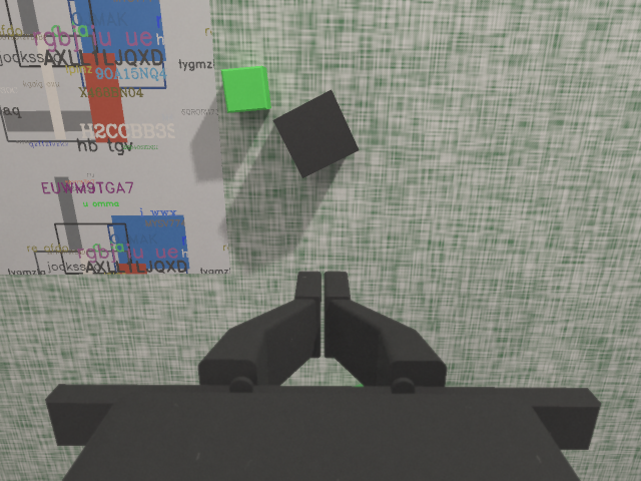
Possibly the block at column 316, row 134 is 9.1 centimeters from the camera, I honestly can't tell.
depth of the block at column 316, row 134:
28.1 centimeters
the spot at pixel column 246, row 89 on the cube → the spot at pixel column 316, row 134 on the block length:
5.8 centimeters
